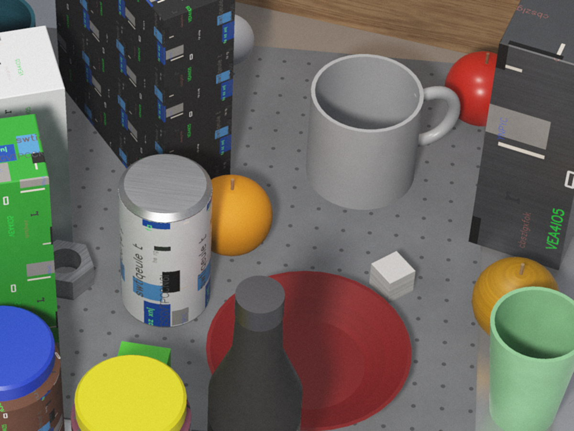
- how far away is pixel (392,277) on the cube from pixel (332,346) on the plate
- A string stretched from pixel (332,346) on the plate to pixel (392,277) on the cube would measure 0.2 ft.
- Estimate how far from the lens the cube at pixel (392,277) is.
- The camera sees the cube at pixel (392,277) at a depth of 5 ft.
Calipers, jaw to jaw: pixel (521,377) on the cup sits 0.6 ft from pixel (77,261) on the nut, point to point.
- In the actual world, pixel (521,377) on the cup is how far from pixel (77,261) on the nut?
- The vector from pixel (521,377) on the cup to pixel (77,261) on the nut has a length of 0.6 ft.
